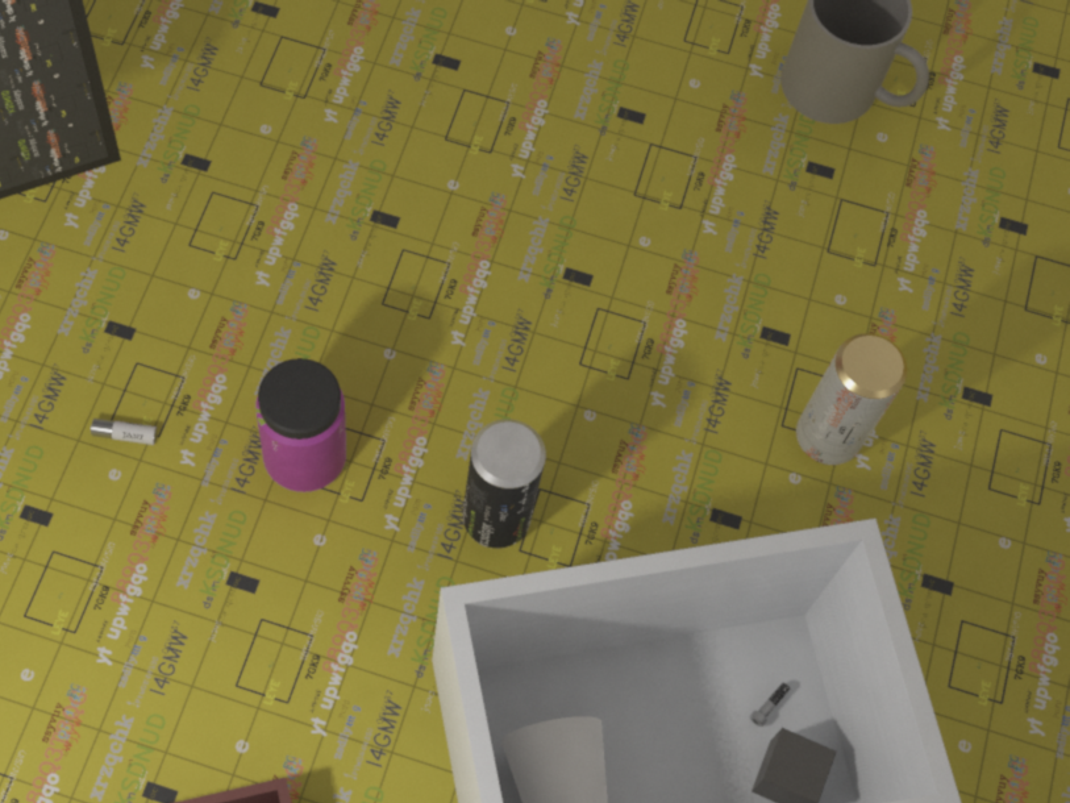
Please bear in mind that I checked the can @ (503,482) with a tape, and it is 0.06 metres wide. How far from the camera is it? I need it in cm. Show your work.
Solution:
Real size = 6.0 cm (as stated)
Edge pixels: (467, 475), (537, 491)
Apparent size = √((537 - 467)² + (491 - 475)²) = 72 px
Focal length ≈ 1710 px
Distance from the camera = focal length · real size / apparent size = 1710 · 6.0 / 72 = 142.5 cm
